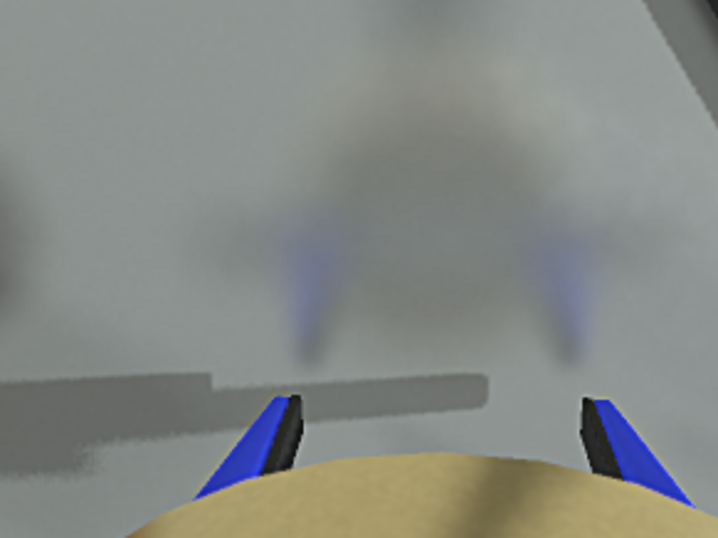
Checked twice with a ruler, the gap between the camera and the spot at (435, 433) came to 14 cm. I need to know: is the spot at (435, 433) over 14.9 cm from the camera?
no
